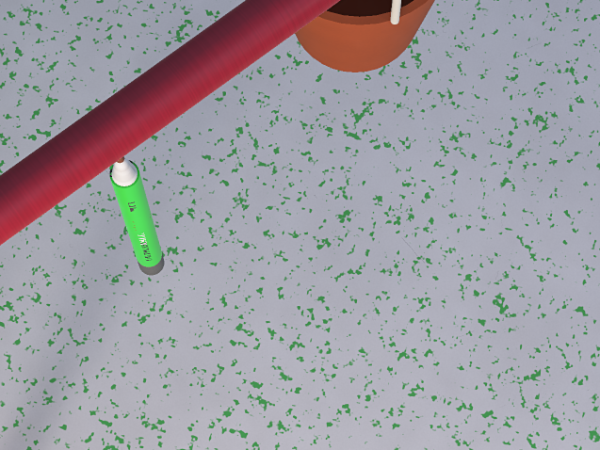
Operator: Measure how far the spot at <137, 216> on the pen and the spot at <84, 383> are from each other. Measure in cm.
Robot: 33 cm
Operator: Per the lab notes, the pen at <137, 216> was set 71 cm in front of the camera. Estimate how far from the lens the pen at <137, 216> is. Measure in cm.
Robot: 71 cm
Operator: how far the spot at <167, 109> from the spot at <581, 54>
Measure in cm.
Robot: 47 cm
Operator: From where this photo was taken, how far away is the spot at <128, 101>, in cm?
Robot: 63 cm
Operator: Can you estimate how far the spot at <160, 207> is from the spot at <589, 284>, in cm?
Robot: 21 cm
